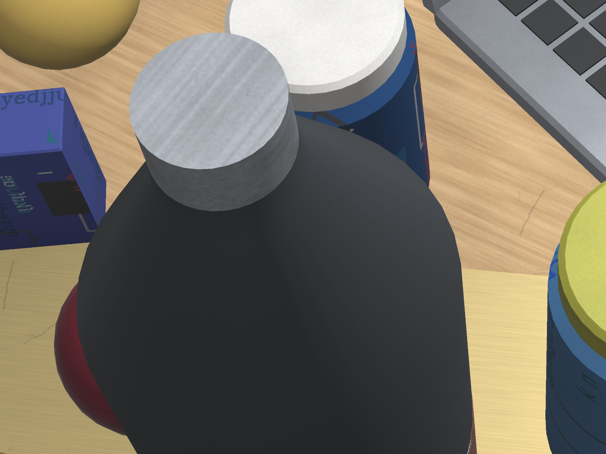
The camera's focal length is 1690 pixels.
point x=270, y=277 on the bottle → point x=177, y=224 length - 2.1 centimetres.
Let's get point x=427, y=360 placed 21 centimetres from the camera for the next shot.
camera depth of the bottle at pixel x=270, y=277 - 33.4 centimetres.
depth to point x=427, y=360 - 36.4 centimetres.
